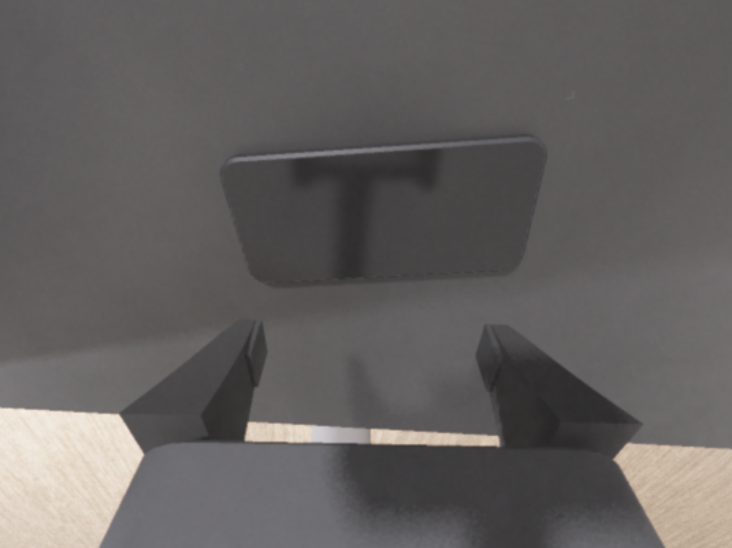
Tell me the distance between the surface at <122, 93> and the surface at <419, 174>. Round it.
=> 14 cm
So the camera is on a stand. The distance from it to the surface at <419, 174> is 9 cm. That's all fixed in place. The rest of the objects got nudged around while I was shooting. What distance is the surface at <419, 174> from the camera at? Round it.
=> 9 cm
